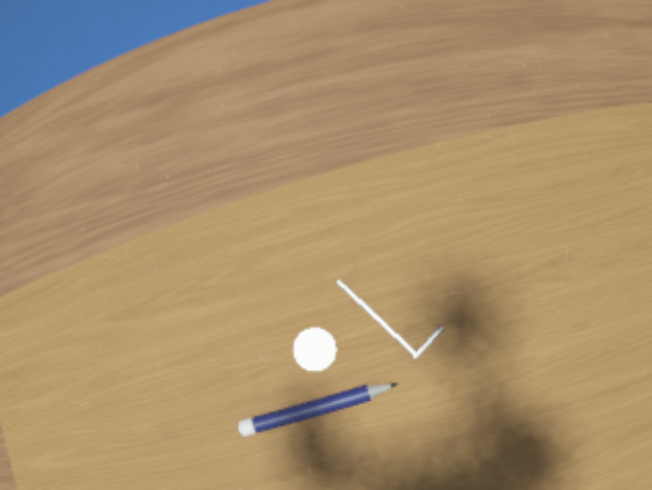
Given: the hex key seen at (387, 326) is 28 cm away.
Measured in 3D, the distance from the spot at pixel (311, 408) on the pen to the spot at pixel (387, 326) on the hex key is 7 cm.
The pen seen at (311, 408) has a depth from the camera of 27 cm.
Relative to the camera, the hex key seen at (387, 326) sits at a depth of 28 cm.
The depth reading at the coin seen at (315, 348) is 28 cm.
